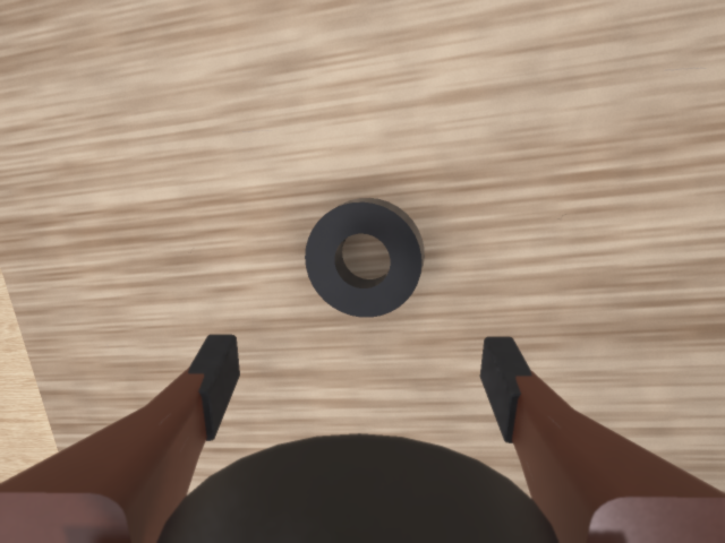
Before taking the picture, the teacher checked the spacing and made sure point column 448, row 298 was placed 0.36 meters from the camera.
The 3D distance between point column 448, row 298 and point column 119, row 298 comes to 0.266 meters.
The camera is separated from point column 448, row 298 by 0.36 meters.
